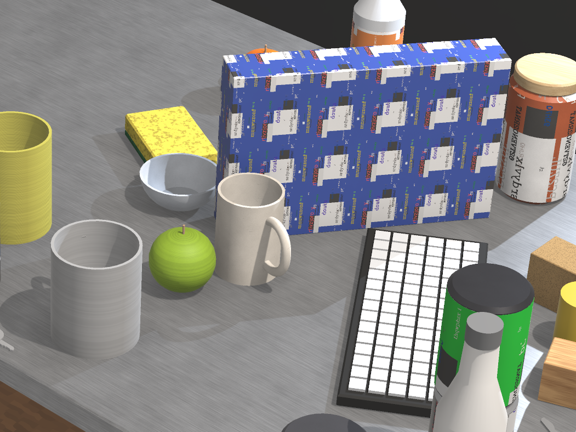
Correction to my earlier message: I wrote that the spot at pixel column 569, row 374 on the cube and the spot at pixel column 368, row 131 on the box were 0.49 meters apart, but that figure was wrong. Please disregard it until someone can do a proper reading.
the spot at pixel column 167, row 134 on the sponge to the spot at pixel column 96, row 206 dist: 0.14 meters
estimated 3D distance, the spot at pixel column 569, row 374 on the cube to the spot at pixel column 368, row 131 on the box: 0.36 meters
